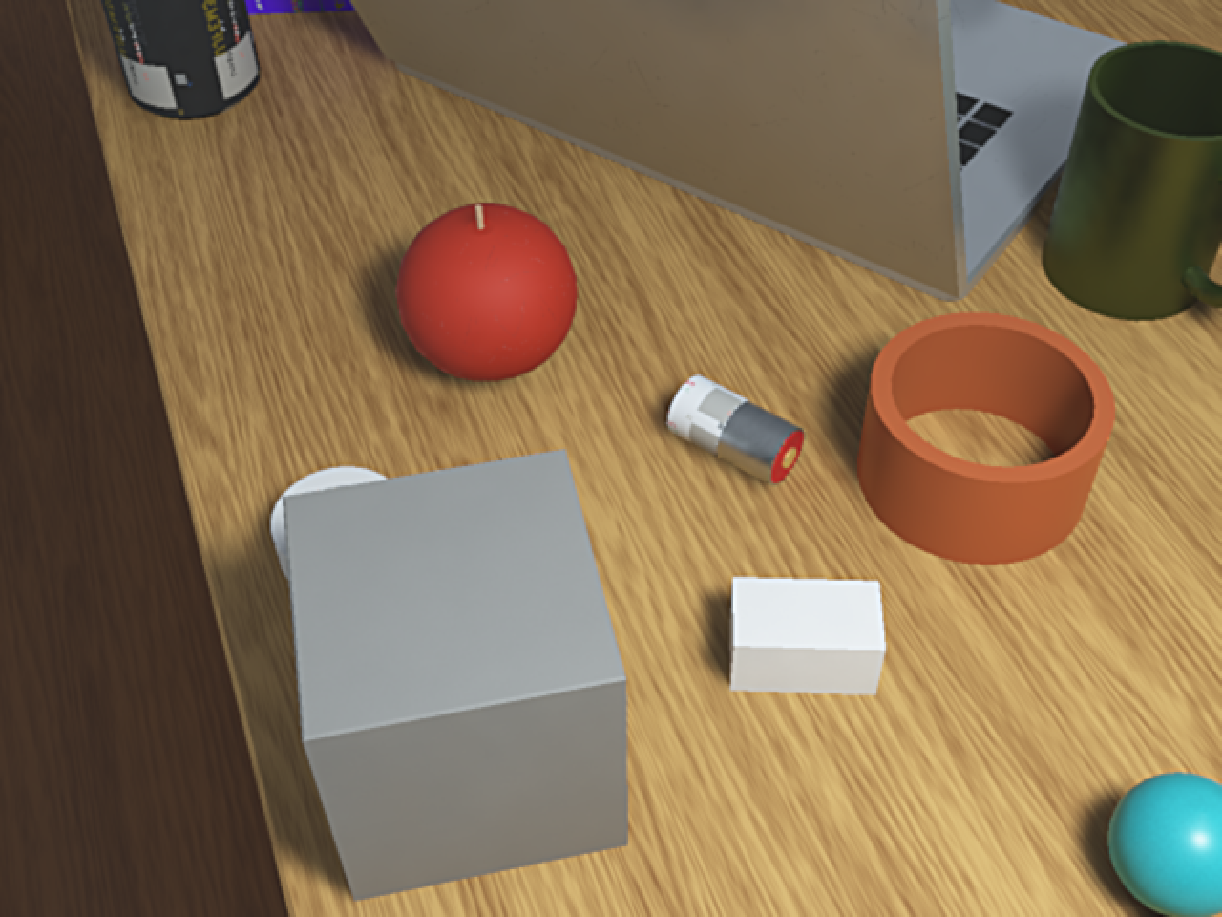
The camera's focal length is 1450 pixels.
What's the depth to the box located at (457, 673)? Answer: ~407 mm
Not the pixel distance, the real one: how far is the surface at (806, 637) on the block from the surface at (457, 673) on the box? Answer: ~145 mm
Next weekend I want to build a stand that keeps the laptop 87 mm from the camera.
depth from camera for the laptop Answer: ~581 mm
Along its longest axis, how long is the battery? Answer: ~55 mm
